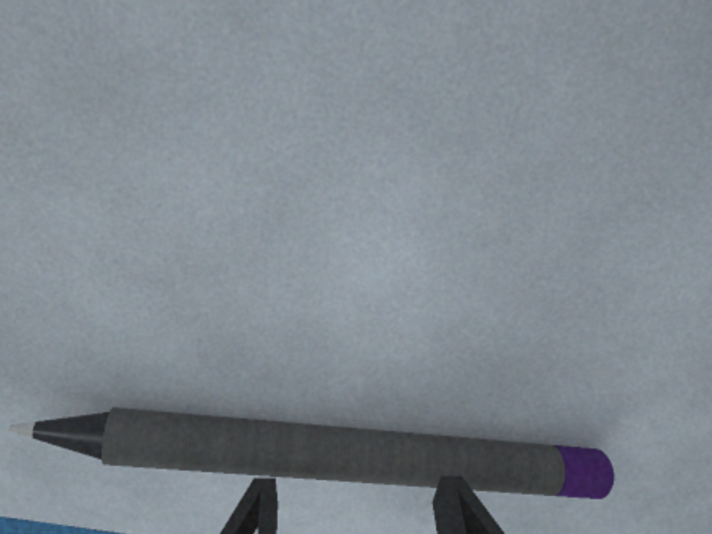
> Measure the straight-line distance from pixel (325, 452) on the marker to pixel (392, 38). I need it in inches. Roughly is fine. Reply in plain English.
Around 3 inches, point to point.
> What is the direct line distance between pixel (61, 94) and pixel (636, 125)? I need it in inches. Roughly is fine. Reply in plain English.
Approximately 3 inches.
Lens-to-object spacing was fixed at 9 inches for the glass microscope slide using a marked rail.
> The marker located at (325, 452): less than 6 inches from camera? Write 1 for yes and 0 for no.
1
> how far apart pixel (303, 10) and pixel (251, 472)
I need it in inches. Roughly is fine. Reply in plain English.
Around 4 inches.
